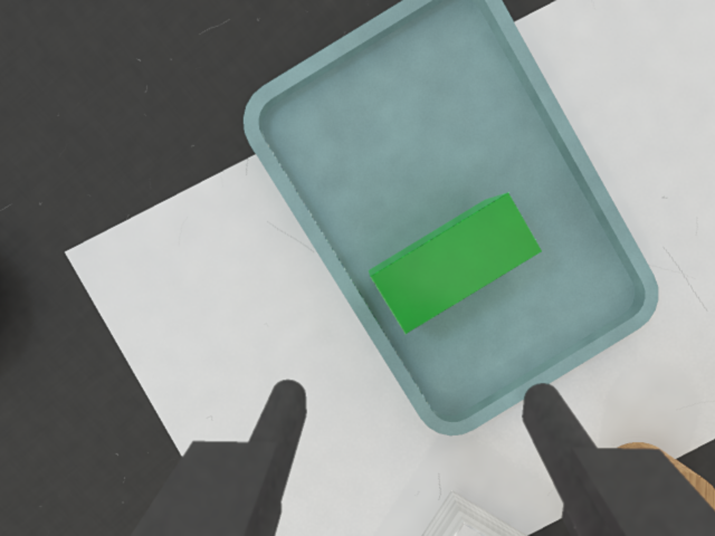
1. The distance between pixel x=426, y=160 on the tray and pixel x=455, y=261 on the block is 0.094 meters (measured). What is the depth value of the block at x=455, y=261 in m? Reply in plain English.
The distance from the camera to the block at x=455, y=261 is 0.286 meters.
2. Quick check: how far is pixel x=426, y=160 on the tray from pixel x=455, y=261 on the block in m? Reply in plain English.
The vector from pixel x=426, y=160 on the tray to pixel x=455, y=261 on the block has a length of 0.094 meters.
